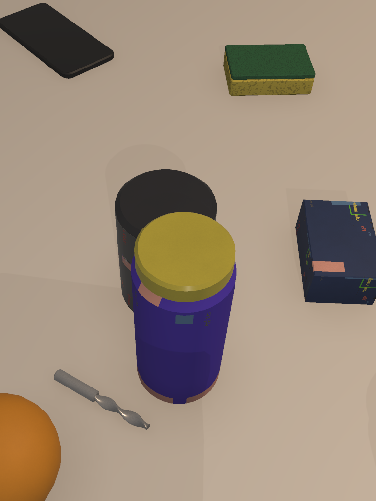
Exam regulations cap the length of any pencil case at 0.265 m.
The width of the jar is 0.061 m.
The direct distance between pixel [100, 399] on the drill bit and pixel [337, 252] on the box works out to 0.225 m.
